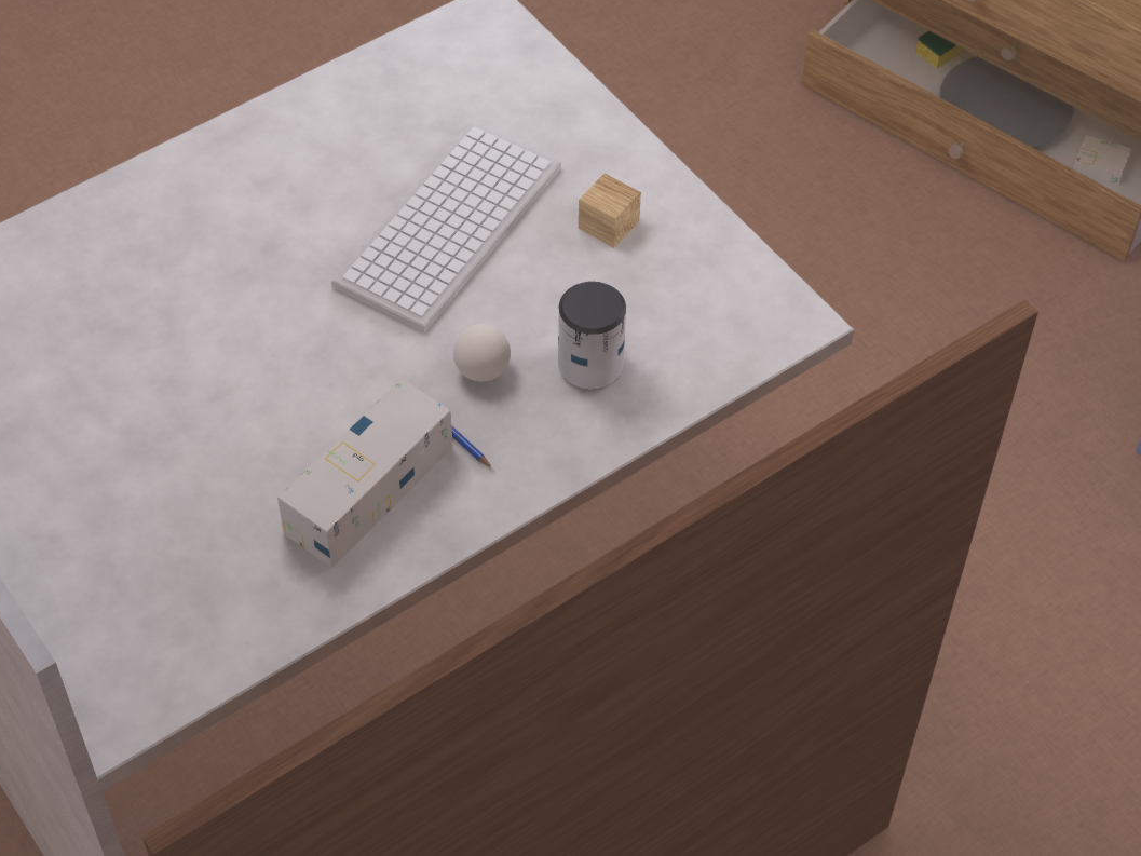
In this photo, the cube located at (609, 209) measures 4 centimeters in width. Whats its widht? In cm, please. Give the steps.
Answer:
Physical span ~ 4.0 cm (as stated)
Answer: 4.0 cm
